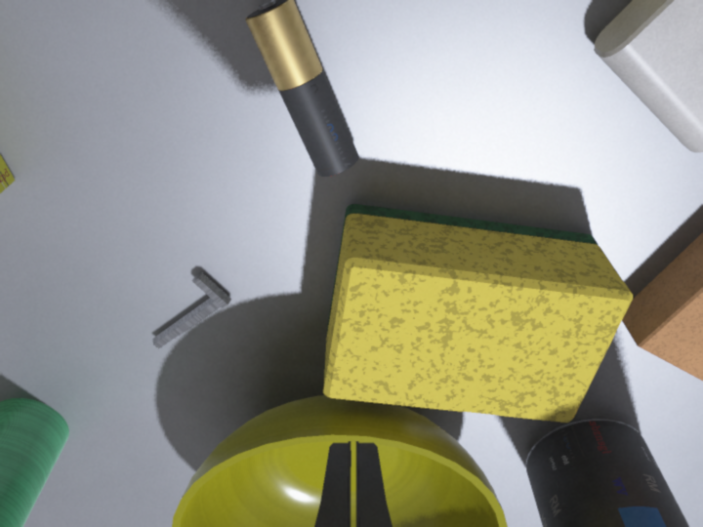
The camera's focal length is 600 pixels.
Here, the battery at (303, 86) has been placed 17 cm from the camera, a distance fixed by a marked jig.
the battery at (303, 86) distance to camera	17 cm
